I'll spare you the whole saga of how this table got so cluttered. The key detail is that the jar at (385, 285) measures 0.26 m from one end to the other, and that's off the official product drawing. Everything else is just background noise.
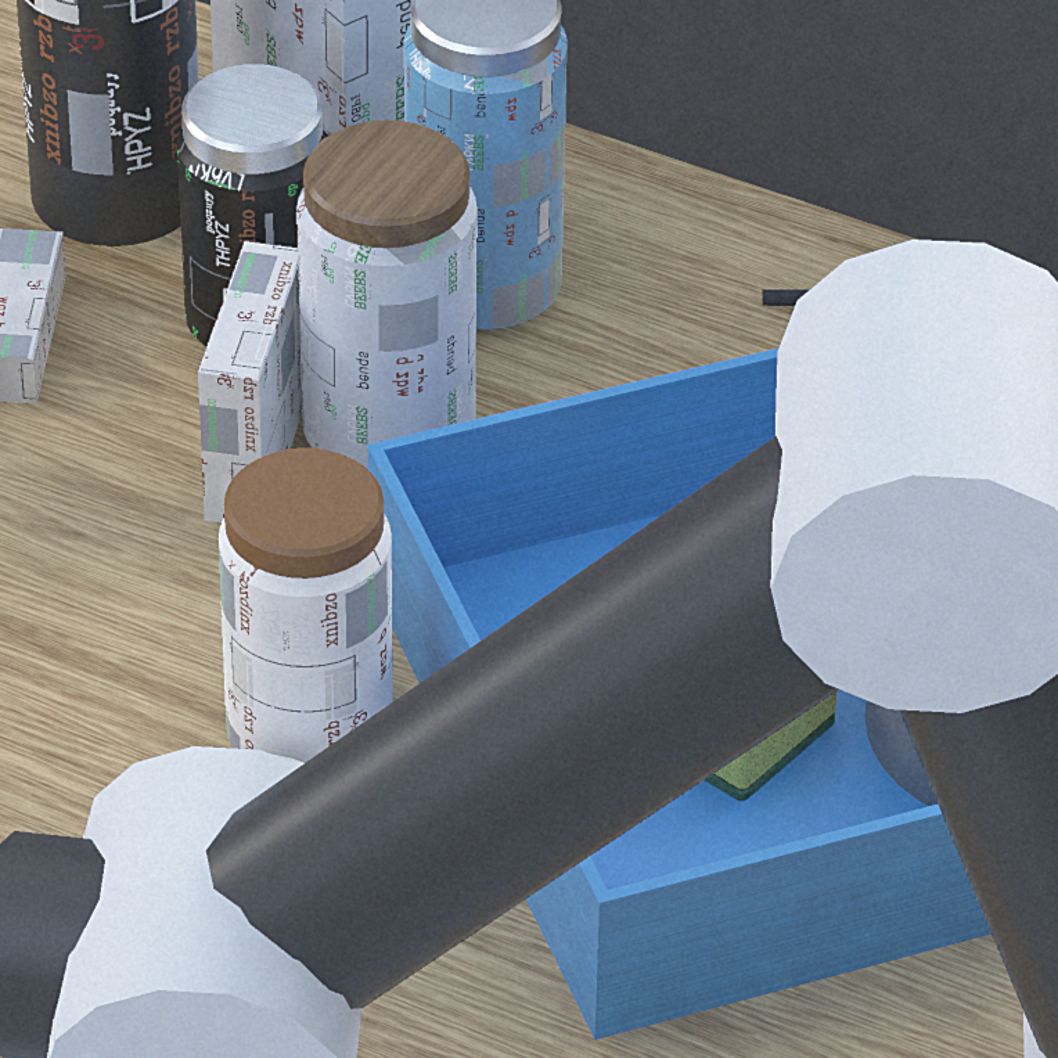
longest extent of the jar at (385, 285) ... 0.26 m
